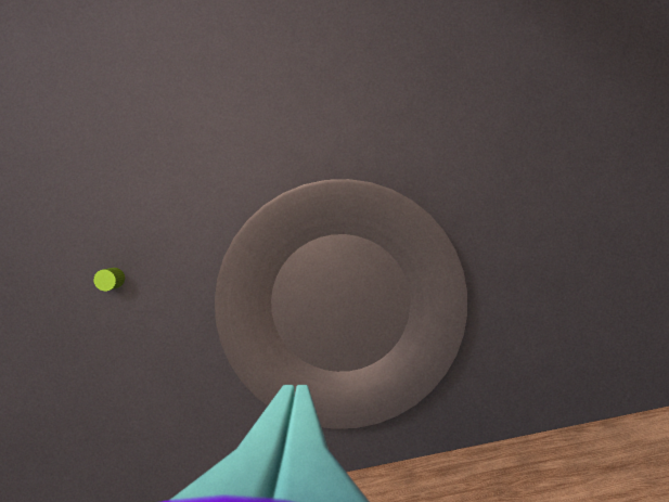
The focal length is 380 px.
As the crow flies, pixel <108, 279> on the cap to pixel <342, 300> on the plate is 20 centimeters.
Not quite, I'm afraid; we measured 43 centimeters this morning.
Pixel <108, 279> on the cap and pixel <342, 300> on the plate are 43 centimeters apart.
